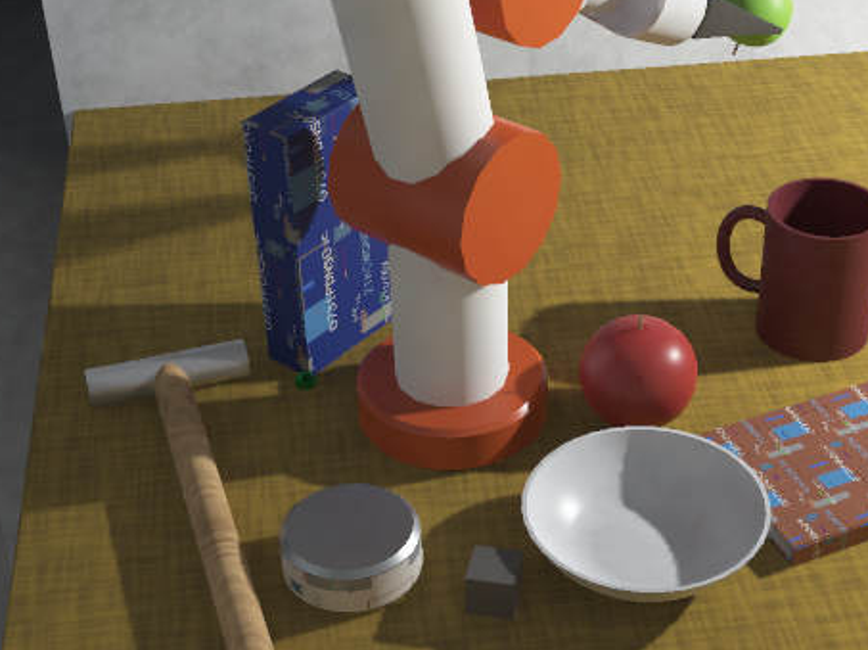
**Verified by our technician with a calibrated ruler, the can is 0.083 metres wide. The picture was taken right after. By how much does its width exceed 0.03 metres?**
That comes to 0.053 metres.

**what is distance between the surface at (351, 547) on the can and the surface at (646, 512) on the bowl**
It comes to 0.194 metres.

